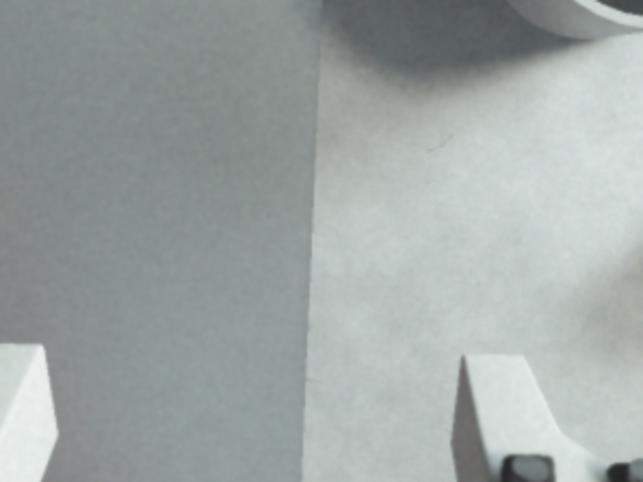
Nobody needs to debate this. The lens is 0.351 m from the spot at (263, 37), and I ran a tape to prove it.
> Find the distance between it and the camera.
0.351 m
